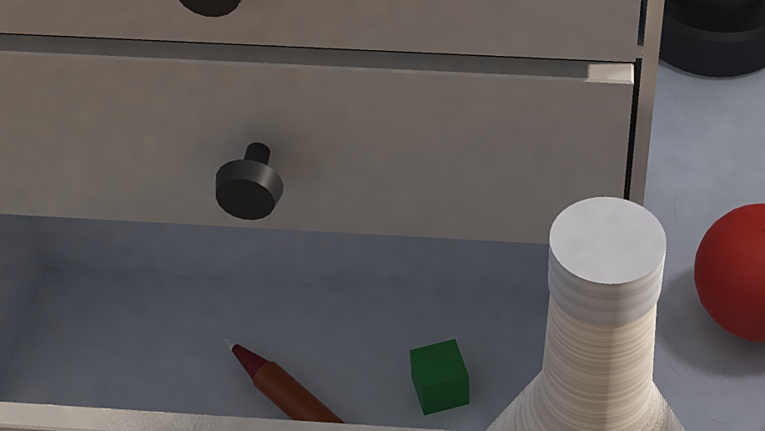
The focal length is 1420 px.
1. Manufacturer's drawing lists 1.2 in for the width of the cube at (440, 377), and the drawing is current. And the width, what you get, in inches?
1.2 in
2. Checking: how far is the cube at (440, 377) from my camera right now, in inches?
31.3 in
